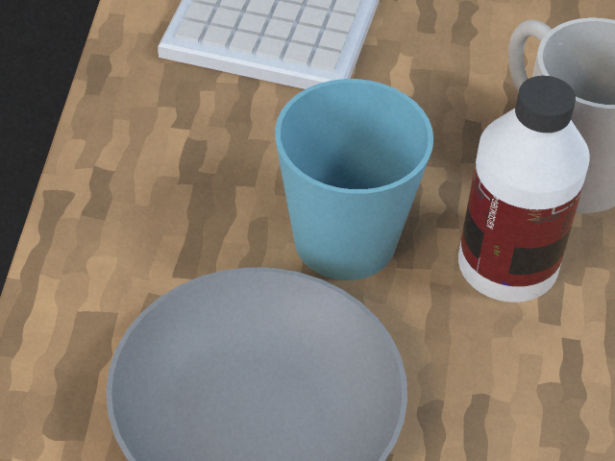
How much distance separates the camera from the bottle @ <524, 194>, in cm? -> roughly 74.4 cm
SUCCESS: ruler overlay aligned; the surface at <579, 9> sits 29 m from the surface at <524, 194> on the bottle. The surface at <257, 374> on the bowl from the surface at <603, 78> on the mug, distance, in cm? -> roughly 29.6 cm
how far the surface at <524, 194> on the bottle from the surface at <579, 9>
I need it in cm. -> It looks closer to 29 cm, so I'd double-check that 29 m.
